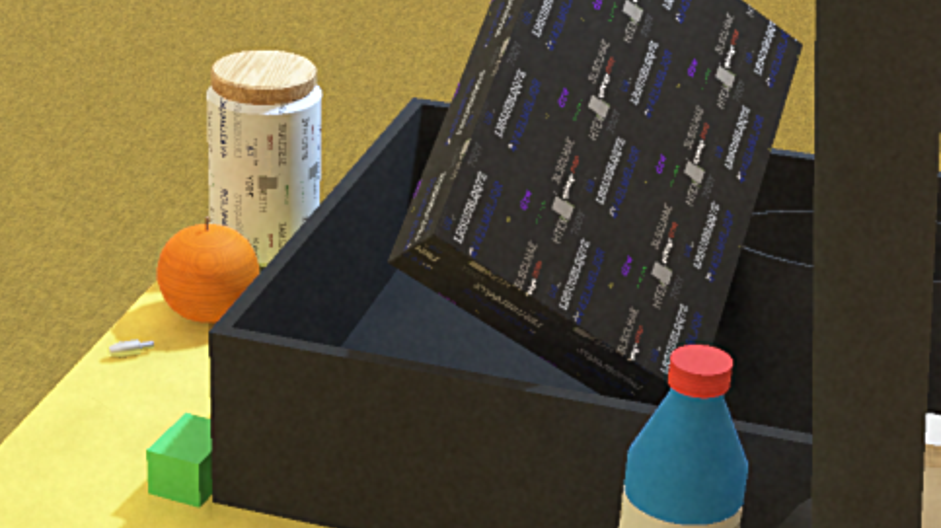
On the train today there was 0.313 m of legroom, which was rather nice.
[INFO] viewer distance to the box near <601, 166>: 1.066 m
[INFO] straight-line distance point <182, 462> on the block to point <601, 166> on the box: 0.307 m
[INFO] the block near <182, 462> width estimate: 0.041 m
